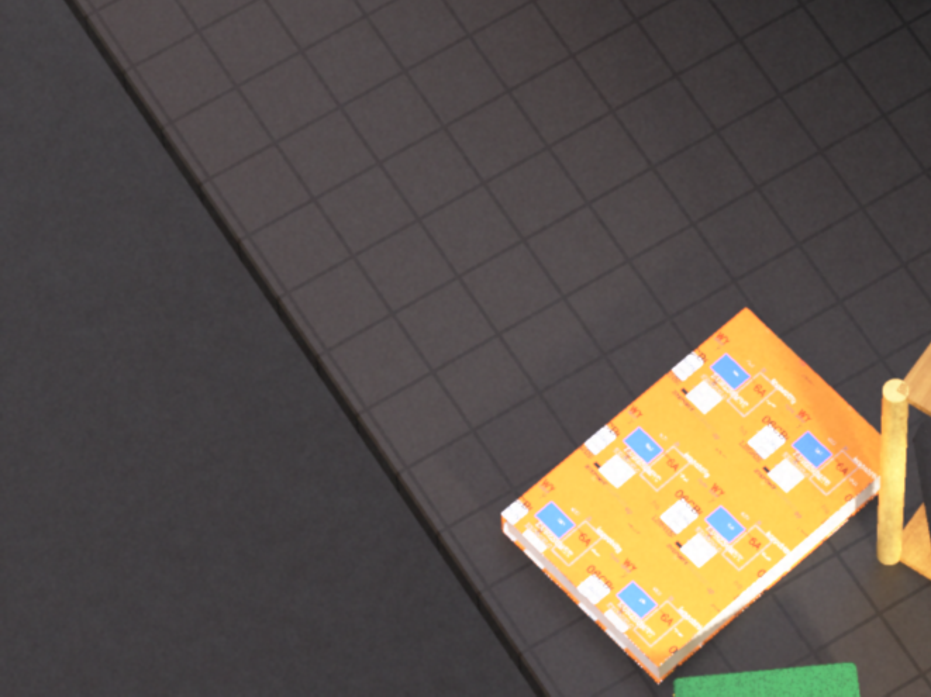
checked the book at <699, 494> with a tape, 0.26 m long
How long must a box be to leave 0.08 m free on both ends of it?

0.42 m

